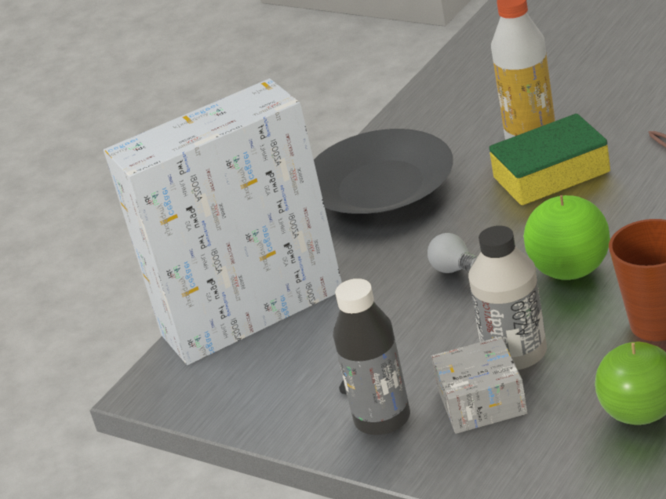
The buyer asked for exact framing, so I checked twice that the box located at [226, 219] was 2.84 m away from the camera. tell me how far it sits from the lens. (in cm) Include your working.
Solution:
Depth = 284.0 cm (your figure)
No estimate is needed, so the answer is 284.0 cm.
